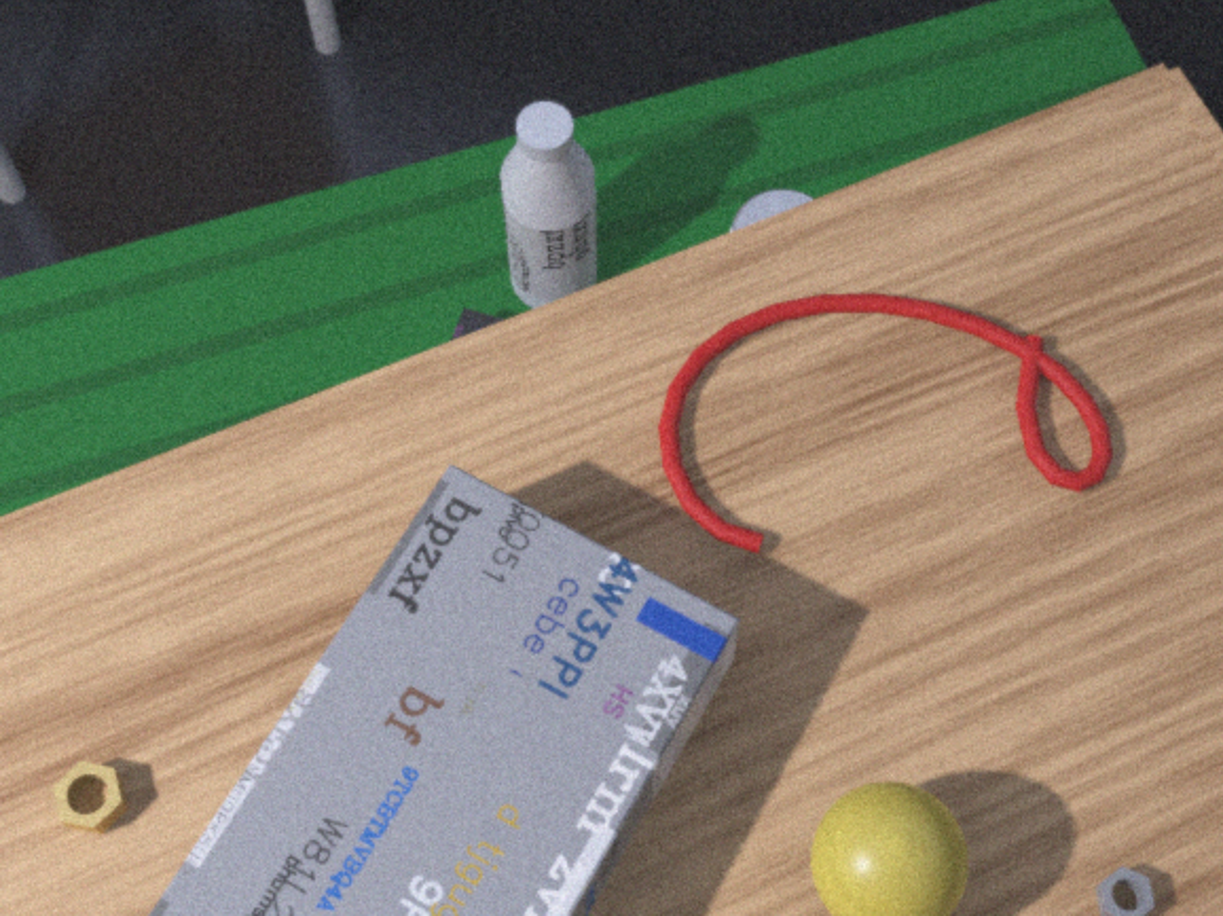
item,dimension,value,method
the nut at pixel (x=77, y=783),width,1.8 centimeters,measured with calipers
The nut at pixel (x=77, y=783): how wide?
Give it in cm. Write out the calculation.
Real span = 1.8 cm (your figure)
Answer: 1.8 cm
